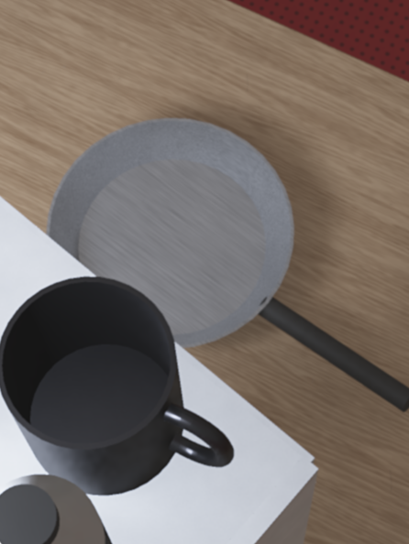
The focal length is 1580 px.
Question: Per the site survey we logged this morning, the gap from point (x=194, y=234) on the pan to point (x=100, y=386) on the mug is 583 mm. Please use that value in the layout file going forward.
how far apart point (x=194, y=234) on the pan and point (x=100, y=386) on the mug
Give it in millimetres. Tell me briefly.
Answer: 583 mm, going by the figure you gave.

